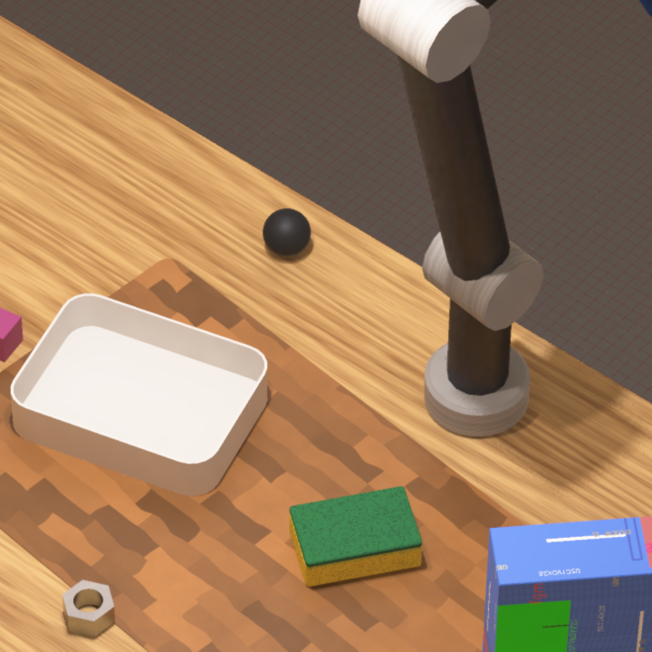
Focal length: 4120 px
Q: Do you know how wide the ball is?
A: 0.04 m
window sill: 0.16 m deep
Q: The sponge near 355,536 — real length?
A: 0.1 m
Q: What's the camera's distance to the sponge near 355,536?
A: 3.39 m
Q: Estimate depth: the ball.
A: 3.62 m
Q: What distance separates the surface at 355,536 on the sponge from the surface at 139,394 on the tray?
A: 0.26 m
